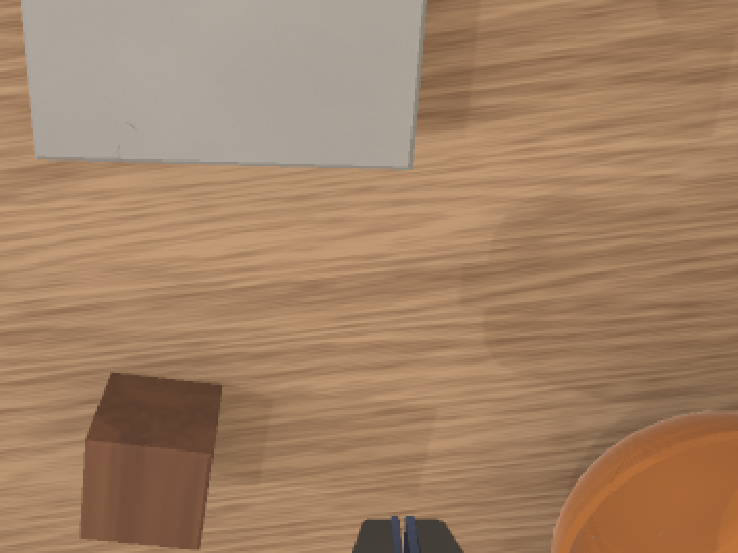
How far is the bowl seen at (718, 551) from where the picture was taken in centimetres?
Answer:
28.9
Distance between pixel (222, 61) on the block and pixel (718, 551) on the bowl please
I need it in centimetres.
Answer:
23.9
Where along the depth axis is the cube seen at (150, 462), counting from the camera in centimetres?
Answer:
21.7
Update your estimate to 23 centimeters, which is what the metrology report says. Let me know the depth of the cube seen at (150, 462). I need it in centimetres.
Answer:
23
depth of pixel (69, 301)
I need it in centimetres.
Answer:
24.5
